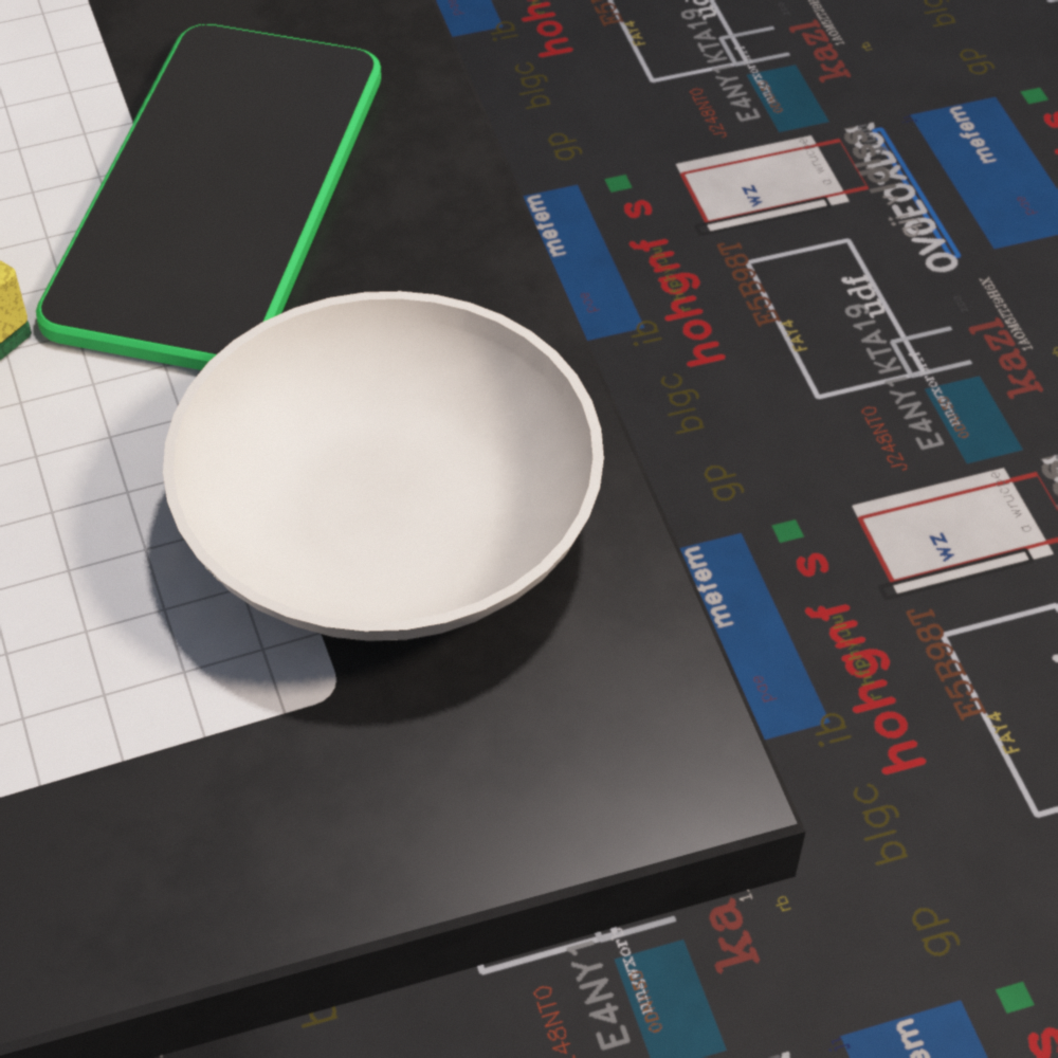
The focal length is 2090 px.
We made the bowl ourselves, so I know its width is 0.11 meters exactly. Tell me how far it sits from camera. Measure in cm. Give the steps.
True size = 11.0 cm (your figure)
Edge pixels: (164, 466), (601, 466)
Apparent size = 601 - 164 = 437 px
Depth = focal length * true size / apparent size = 2090 * 11.0 / 437 = 52.6 cm
